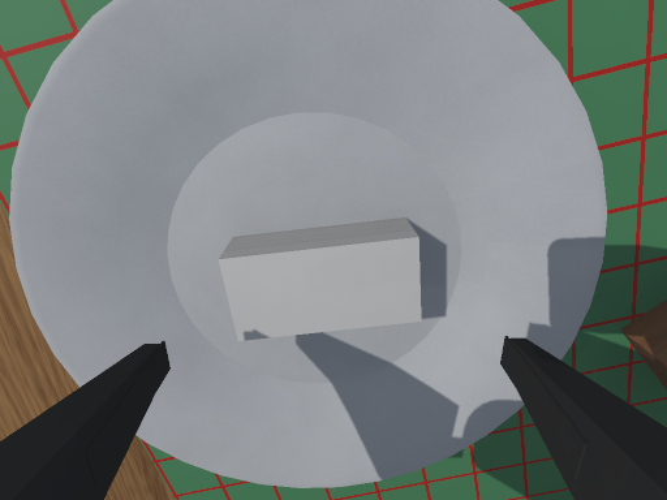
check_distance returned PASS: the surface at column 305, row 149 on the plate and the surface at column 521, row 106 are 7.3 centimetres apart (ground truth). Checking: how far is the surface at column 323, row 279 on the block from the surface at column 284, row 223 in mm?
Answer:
31 millimeters
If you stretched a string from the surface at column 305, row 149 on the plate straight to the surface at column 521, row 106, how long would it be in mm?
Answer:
73 millimeters
